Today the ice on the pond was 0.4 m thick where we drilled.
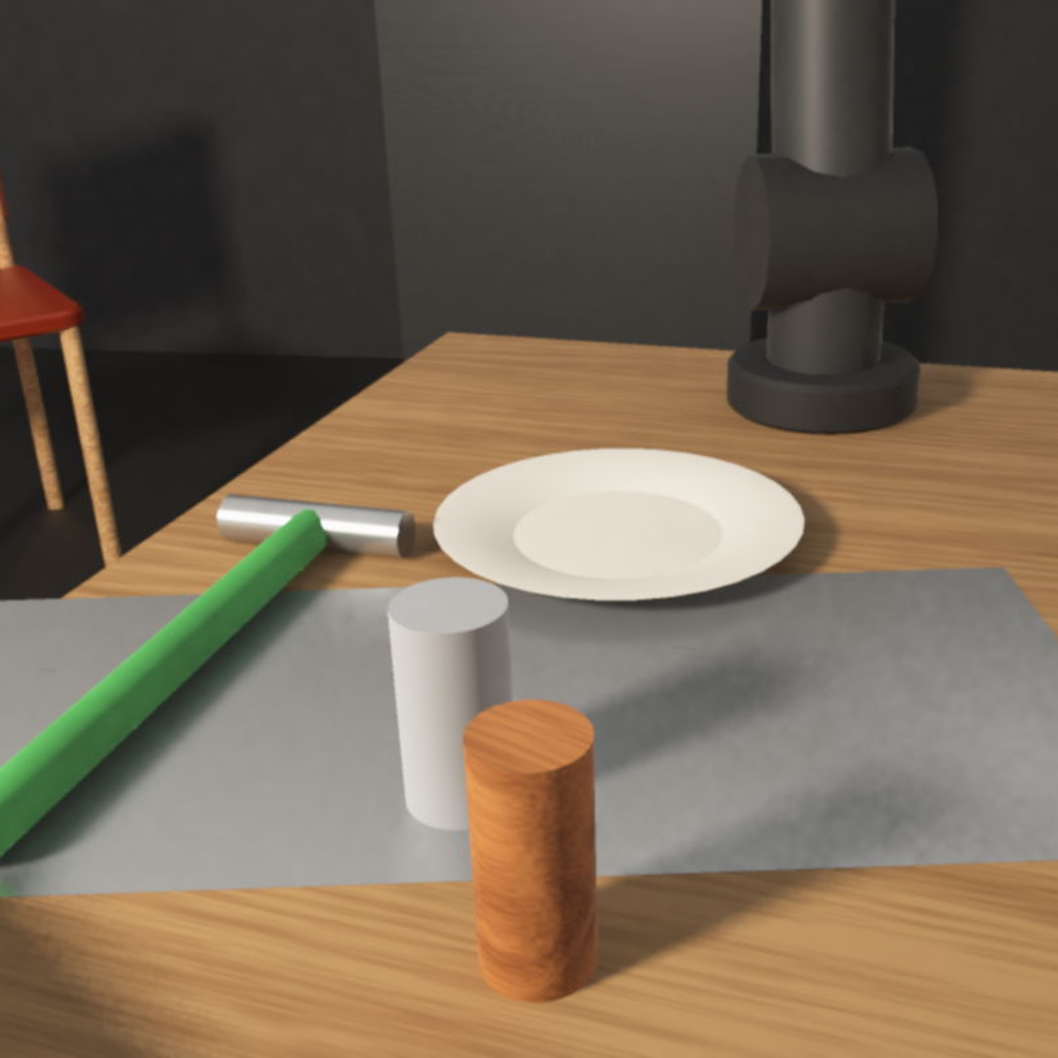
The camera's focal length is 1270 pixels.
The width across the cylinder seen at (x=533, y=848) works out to 0.038 m.
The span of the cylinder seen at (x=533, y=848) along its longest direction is 0.097 m.
